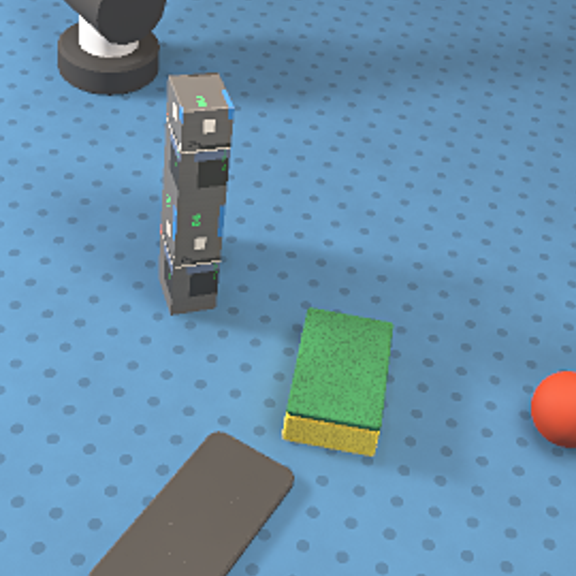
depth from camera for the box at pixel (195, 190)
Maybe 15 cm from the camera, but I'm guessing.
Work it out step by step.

True span ≈ 4.9 cm
Edges: (162, 192), (224, 195)
Span in the image = sqrt((224 - 162)^2 + (195 - 192)^2) = 62 px
Focal length ≈ 1120 px
Depth = focal length * true span / span in the image = 1120 * 4.9 / 62 = 88.5 cm
